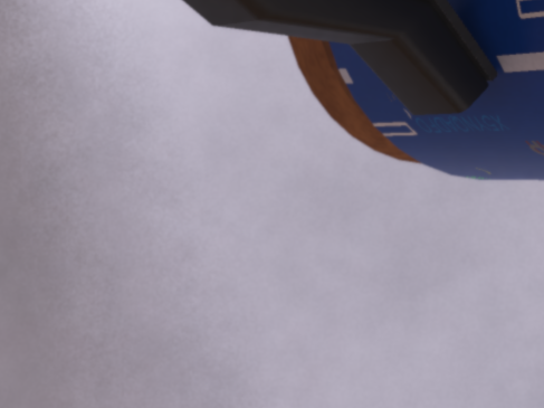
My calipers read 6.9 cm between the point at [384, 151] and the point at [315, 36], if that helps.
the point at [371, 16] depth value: 27.8 cm
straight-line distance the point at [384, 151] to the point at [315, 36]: 6.9 cm
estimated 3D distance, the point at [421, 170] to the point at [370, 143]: 16.2 cm
